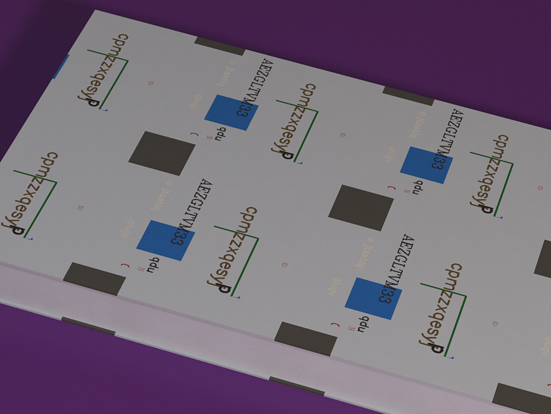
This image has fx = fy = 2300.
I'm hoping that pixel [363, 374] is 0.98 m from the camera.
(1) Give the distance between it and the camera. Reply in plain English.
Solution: Seen from the camera, pixel [363, 374] lies at a depth of 0.895 m.
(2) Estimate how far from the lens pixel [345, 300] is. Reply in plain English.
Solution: The range from the camera to pixel [345, 300] is 0.915 m.
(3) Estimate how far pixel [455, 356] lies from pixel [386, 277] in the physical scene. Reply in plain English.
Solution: Straight-line distance, pixel [386, 277] to pixel [455, 356]: 0.049 m.
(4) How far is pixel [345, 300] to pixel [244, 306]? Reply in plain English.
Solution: The straight-line distance between pixel [345, 300] and pixel [244, 306] is 0.041 m.
